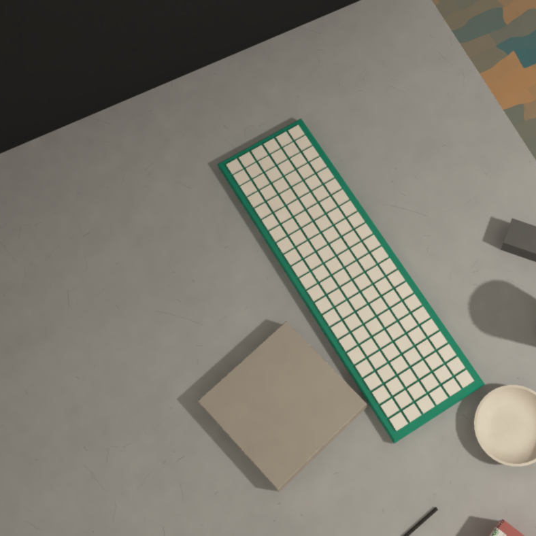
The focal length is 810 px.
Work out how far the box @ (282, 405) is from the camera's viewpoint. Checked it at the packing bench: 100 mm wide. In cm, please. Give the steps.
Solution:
Actual size ≈ 10.0 cm (your figure)
Edges: (238, 446), (326, 362)
Size in pixels = √((326 − 238)² + (446 − 362)²) = 122 px
Distance from the camera = focal length × actual size ÷ size in pixels = 810 × 10.0 ÷ 122 = 66.4 cm
